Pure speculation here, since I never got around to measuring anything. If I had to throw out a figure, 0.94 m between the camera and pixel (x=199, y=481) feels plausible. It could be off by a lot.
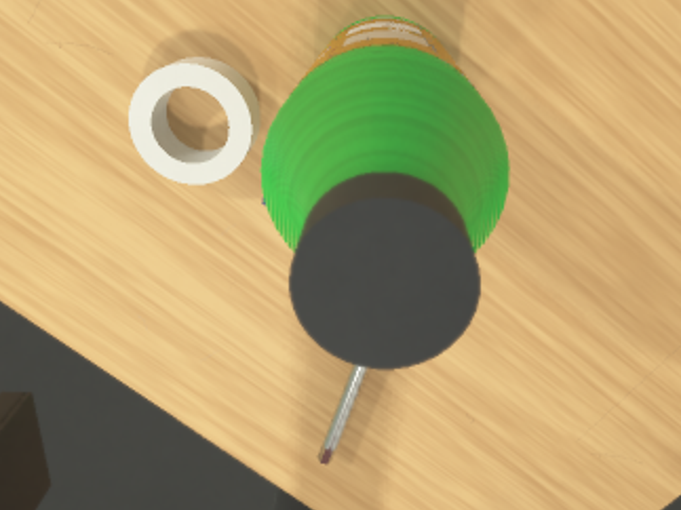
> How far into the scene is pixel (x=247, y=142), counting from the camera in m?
0.254 m.
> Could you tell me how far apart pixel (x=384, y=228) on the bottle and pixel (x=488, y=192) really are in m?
0.044 m.
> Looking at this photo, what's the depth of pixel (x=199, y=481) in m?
1.302 m.
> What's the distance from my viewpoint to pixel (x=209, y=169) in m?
0.26 m.
